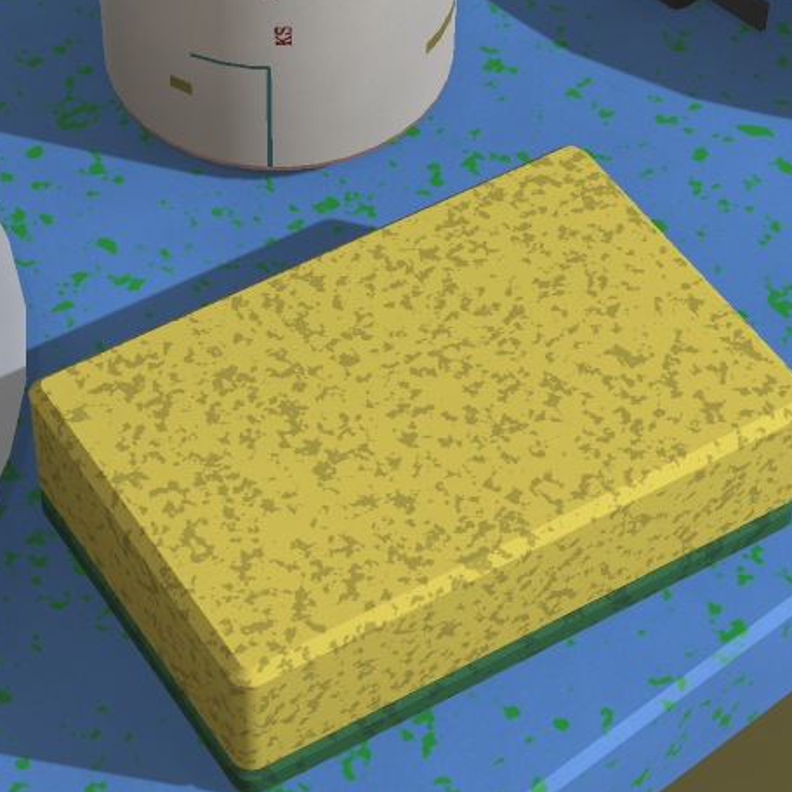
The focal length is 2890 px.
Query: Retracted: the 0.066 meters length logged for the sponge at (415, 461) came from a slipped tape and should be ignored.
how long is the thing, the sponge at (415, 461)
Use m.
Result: 0.11 meters
